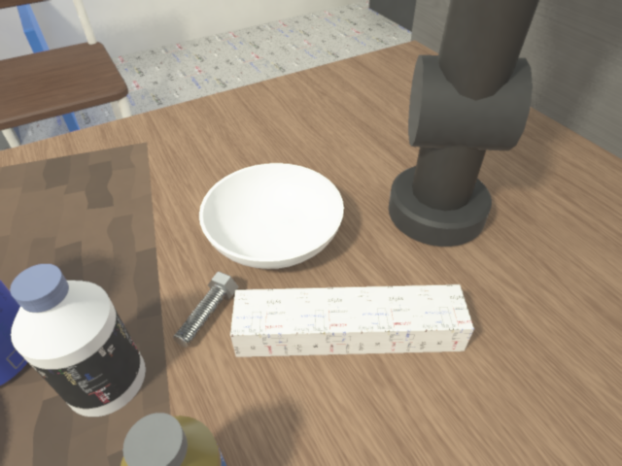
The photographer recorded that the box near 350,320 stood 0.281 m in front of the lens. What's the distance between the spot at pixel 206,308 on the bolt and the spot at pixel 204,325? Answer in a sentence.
I get 0.015 m.
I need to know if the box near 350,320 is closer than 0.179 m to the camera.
No
